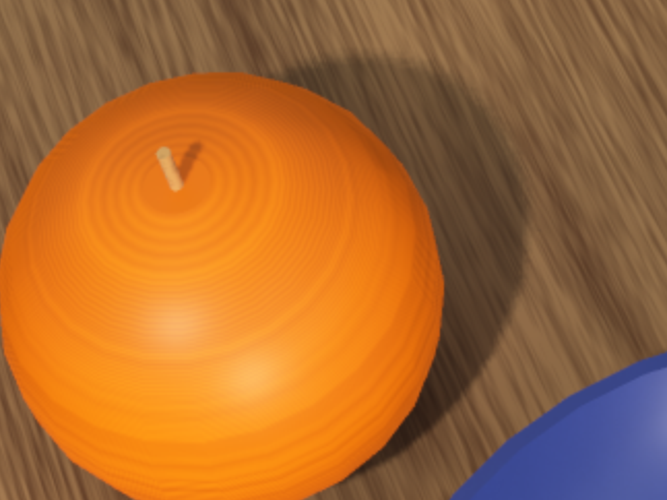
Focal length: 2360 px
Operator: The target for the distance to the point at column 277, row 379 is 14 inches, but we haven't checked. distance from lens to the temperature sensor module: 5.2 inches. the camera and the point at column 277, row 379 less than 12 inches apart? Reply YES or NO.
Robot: NO.
